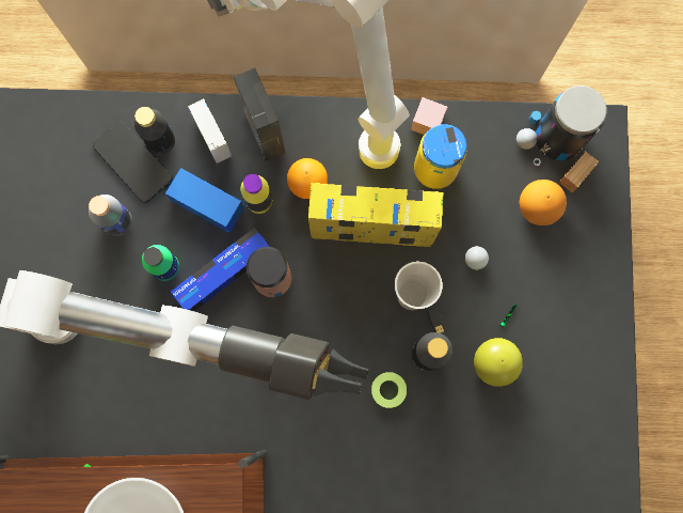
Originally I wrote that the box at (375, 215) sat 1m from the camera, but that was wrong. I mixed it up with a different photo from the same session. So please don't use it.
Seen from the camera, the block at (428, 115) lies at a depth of 1.5m.
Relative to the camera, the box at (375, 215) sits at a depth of 1.3m.
